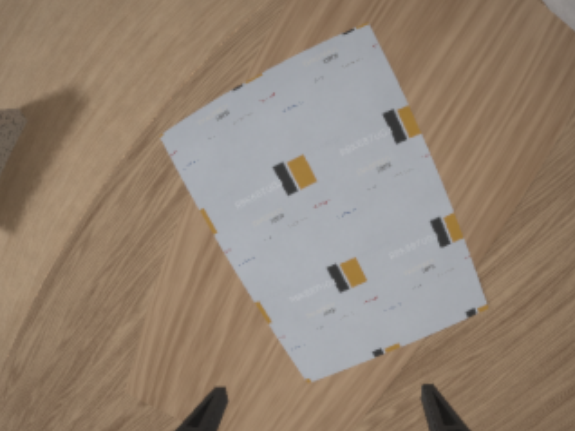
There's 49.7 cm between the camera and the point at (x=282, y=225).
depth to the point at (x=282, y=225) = 49.7 cm
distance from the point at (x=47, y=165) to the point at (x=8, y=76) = 58.2 cm
